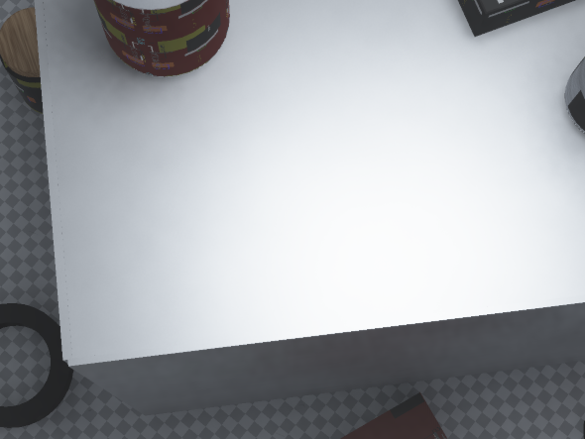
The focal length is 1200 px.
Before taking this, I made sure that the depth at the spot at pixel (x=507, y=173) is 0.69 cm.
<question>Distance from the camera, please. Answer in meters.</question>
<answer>It looks closer to 0.69 meters, so I'd double-check that 0.69 cm.</answer>
